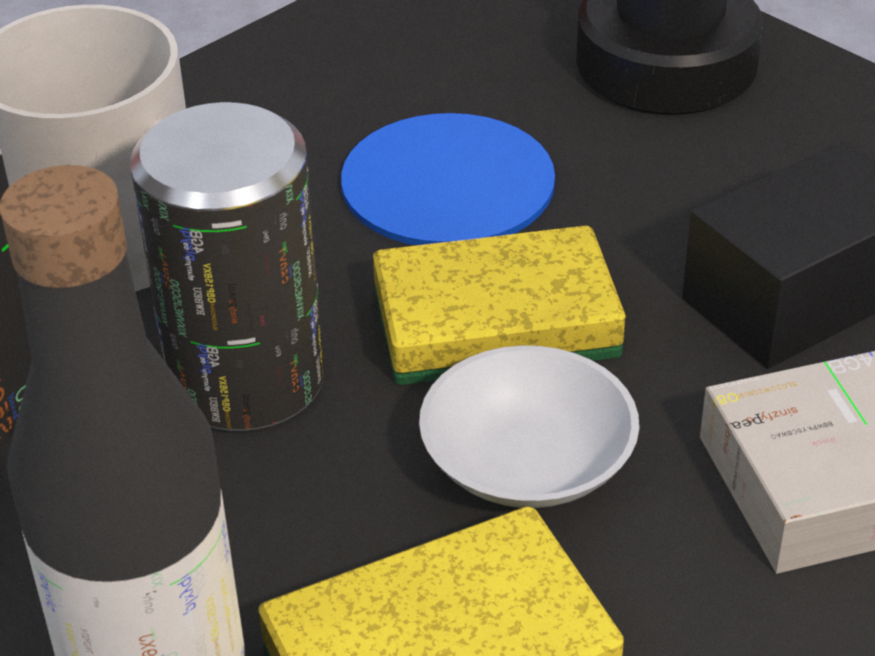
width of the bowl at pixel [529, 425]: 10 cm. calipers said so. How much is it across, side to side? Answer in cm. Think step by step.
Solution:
Real size ≈ 10.0 cm (as stated)
So the width is 10.0 cm.
